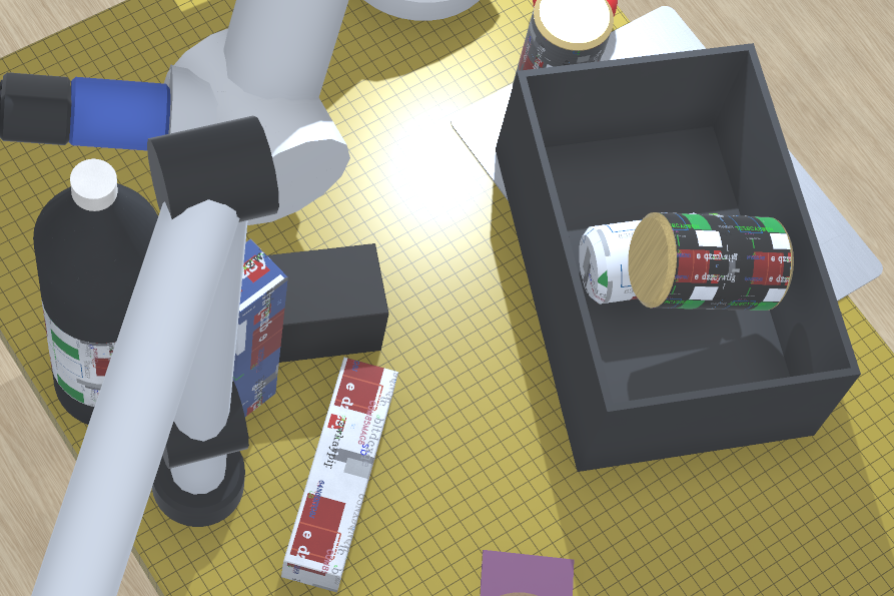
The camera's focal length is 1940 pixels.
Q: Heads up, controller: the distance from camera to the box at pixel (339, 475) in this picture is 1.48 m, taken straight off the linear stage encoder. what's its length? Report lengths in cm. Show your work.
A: Depth ≈ 148.0 cm (as stated)
Edge pixels: (308, 583), (370, 365)
Span in the image = √((370 - 308)² + (583 - 365)²) = 227 px
Real span = depth · span in the image / focal length = 148.0 · 227 / 1940 = 17.3 cm
